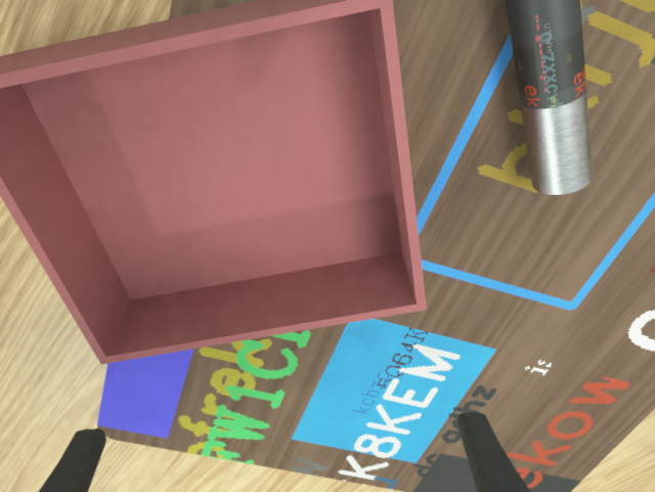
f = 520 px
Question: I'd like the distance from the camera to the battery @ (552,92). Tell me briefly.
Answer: 14.6 cm from the camera.

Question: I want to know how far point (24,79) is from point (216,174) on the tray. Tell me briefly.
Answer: About 6.2 cm apart.

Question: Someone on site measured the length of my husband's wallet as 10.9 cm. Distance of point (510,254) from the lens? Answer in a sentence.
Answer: Point (510,254) sits about 19.8 cm away.

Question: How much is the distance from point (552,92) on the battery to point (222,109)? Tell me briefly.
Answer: Close to 9.6 cm.

